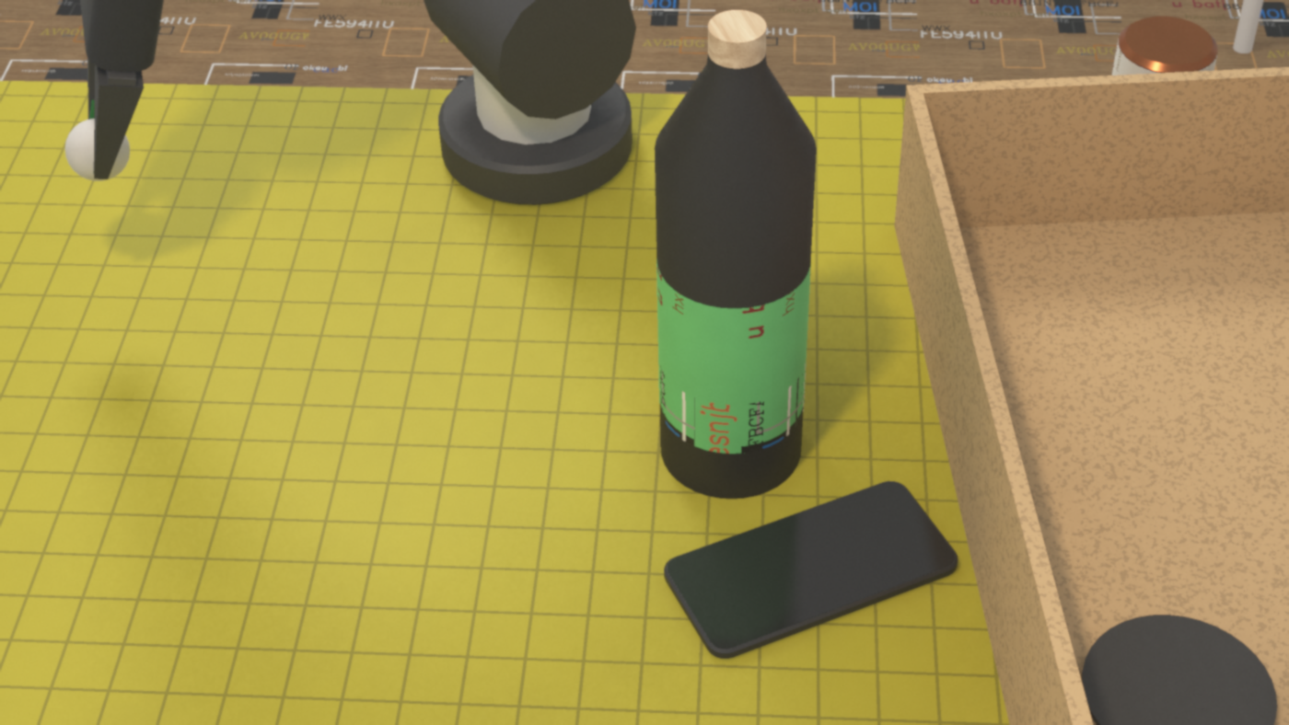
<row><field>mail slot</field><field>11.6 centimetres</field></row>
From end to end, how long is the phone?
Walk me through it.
Distance ≈ 114.3 cm
Edge pixels: (686, 613), (932, 521)
Apparent size = √((932 - 686)² + (613 - 521)²) = 263 px
Focal length ≈ 1970 px
True size = distance · apparent size / focal length = 114.3 · 263 / 1970 = 15.3 cm
